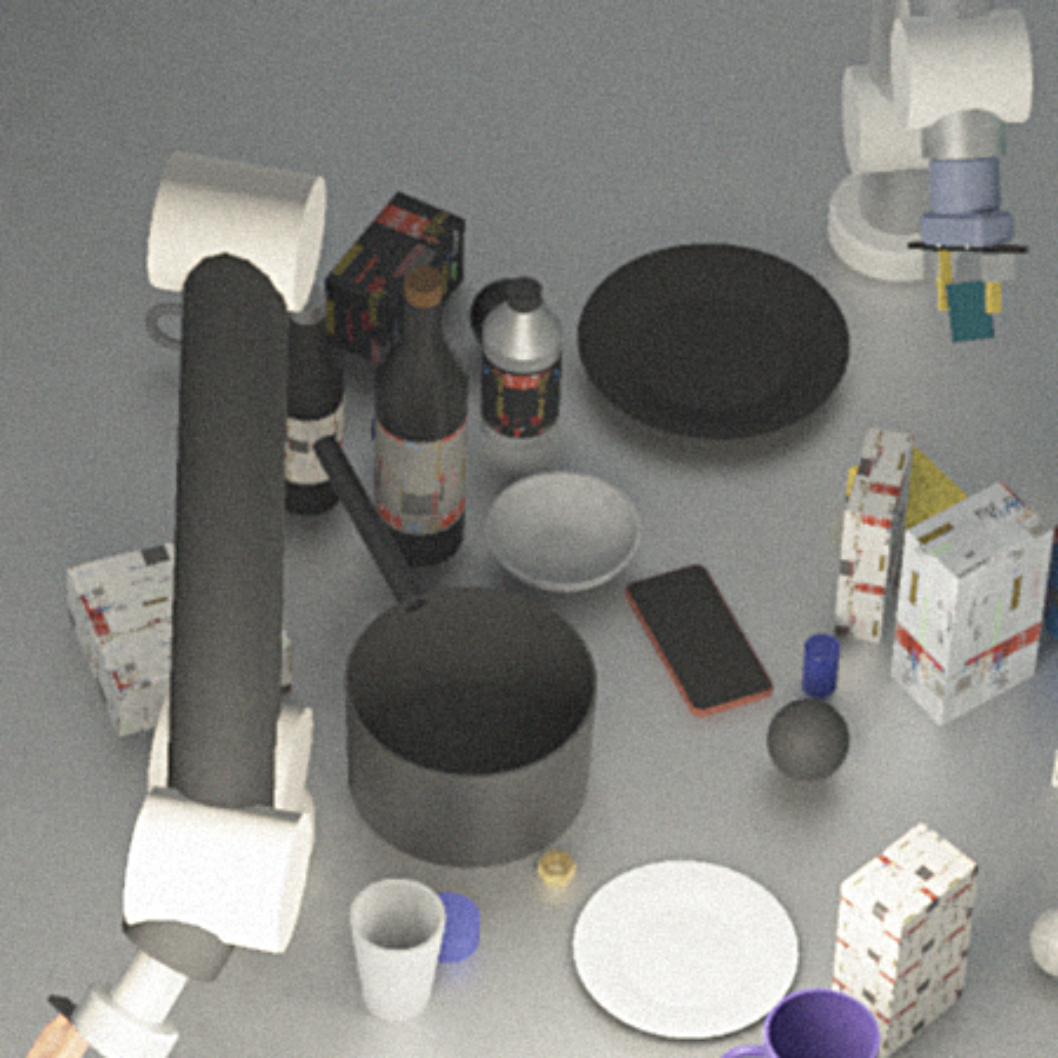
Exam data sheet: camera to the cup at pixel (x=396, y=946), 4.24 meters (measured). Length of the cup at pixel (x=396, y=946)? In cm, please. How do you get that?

Distance from the camera = 424.0 cm (your figure)
Edge pixels: (397, 880), (397, 1019)
Size in the image = 1019 - 880 = 139 px
Focal length: about 6110 px
True size = distance from the camera * size in the image / focal length = 424.0 * 139 / 6110 = 9.6 cm
